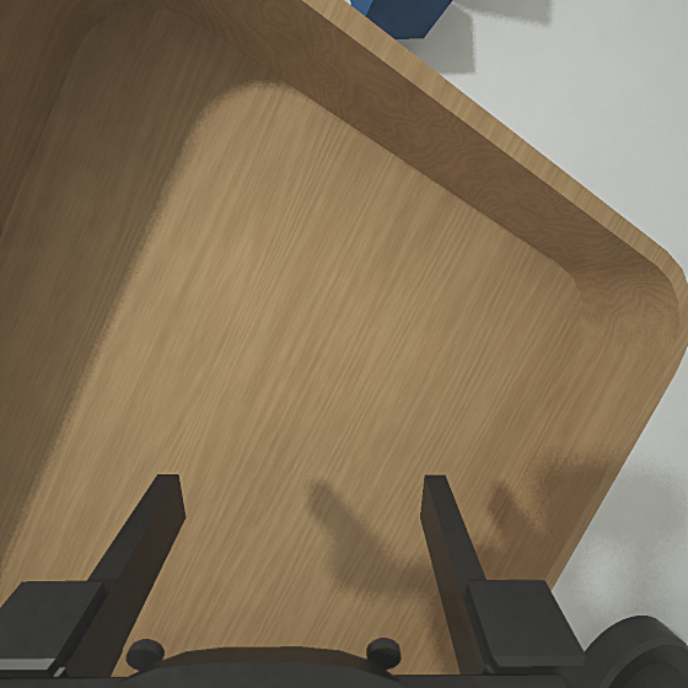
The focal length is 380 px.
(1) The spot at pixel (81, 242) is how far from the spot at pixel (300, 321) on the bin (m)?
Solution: 0.09
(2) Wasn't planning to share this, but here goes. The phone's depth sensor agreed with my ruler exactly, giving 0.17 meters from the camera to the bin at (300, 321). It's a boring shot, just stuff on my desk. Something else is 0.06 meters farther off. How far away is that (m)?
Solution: 0.23
